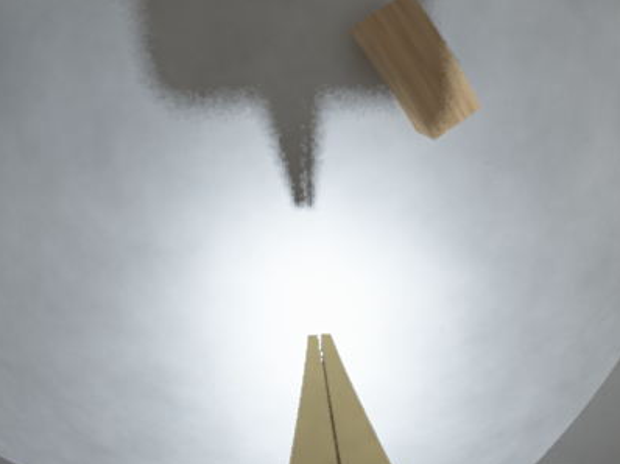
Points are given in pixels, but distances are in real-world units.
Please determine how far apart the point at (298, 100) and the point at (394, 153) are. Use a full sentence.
The segment joining the point at (298, 100) and the point at (394, 153) has a length of 5.4 centimetres.

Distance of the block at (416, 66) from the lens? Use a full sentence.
In camera coordinates, the block at (416, 66) has a depth of 14.2 centimetres.

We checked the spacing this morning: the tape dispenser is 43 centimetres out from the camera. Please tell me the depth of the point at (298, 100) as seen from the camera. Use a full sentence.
The scene depth at the point at (298, 100) is 16.9 centimetres.

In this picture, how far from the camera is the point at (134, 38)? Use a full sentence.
The point at (134, 38) is at a depth of 15.2 centimetres.

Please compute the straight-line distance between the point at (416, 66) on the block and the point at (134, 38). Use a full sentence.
The distance from the point at (416, 66) on the block to the point at (134, 38) is 13.2 centimetres.

